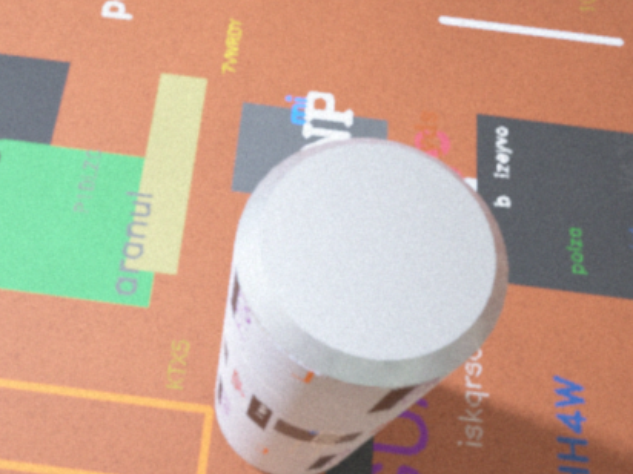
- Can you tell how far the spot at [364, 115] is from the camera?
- 32 centimeters.
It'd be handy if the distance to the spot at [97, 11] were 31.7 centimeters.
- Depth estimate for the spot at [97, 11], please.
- 32.3 centimeters.
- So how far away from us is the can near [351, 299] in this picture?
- 13.6 centimeters.
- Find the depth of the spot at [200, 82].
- 31.5 centimeters.
